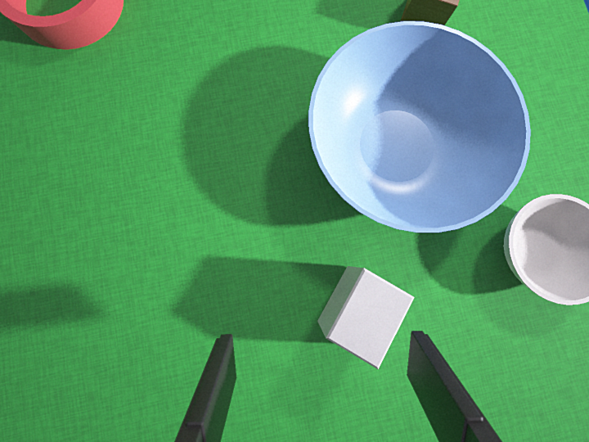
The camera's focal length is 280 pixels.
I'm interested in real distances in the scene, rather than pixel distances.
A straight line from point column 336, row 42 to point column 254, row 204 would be 6.4 inches long.
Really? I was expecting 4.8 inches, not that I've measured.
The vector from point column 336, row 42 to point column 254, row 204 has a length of 6.4 inches.
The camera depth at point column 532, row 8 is 10.2 inches.
